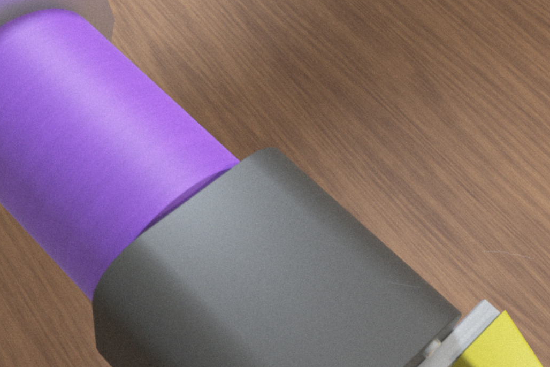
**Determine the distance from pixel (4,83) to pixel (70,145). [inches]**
1 in

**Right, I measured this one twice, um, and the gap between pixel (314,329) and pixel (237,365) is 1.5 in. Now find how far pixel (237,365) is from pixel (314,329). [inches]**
1.5 in

